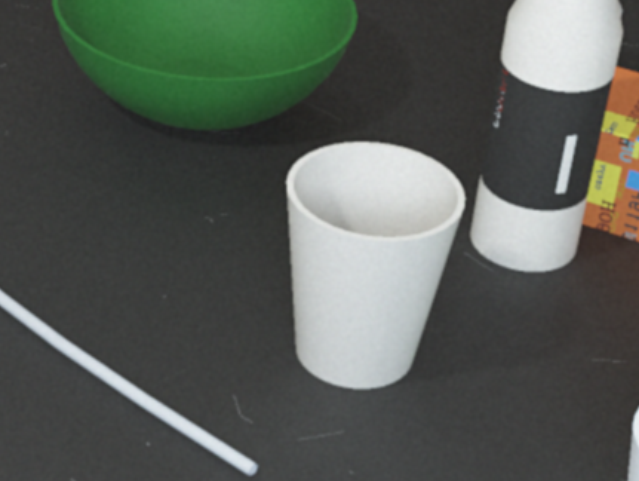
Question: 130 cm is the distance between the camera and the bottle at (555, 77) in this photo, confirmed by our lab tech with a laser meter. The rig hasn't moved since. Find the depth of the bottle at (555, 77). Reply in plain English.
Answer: That's 130 cm.

